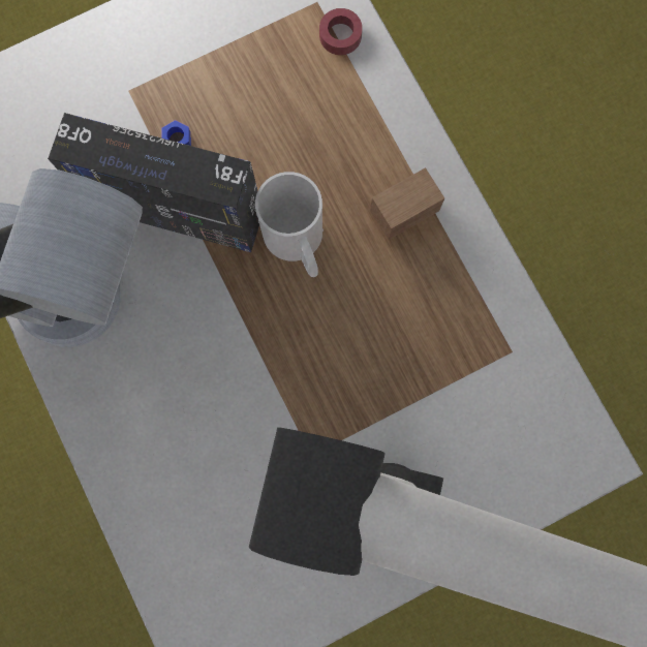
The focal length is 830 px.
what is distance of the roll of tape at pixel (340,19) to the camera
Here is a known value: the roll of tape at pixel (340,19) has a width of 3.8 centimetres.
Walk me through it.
Real size ≈ 3.8 cm, as given
Endpoints: (319, 31), (361, 31)
Size in pixels = 361 − 319 = 42 px
Depth = focal length × real size ÷ size in pixels = 830 × 3.8 ÷ 42 = 75.1 cm
